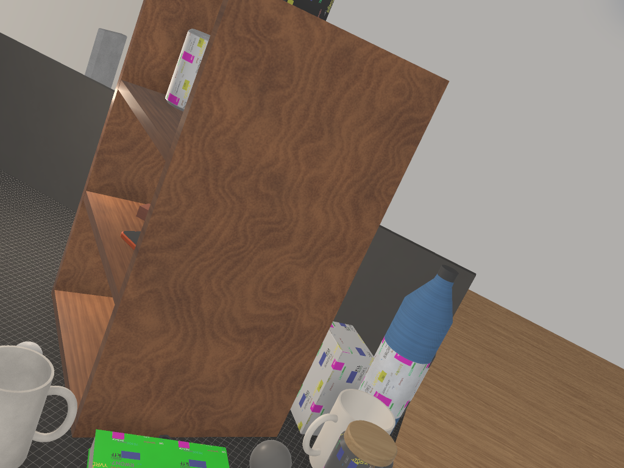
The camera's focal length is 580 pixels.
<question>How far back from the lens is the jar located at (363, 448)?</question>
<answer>around 723 millimetres</answer>
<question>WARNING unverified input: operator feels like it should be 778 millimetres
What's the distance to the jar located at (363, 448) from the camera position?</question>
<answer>around 723 millimetres</answer>
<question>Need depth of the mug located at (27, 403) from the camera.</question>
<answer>around 610 millimetres</answer>
